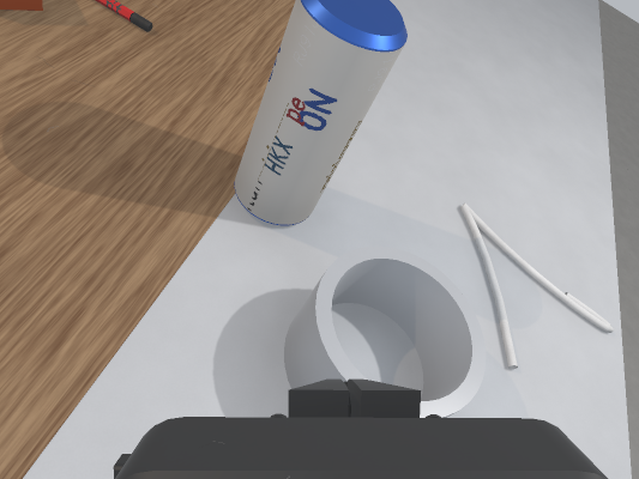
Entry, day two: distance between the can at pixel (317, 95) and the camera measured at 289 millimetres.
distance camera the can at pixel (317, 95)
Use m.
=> The stated value is 0.289 metres.
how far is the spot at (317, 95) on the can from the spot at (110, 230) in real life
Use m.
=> Straight line: 0.161 metres.
